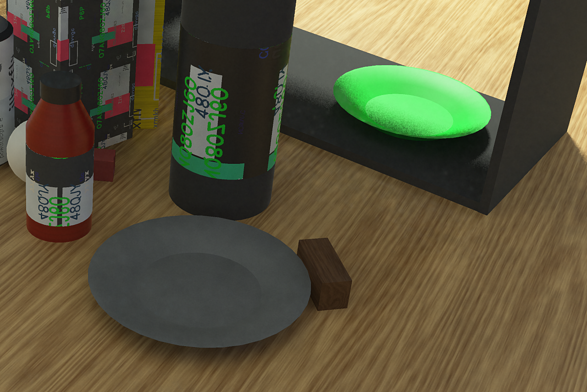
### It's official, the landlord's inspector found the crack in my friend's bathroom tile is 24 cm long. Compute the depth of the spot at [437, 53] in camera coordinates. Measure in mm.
1256 millimetres

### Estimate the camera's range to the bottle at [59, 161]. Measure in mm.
812 millimetres

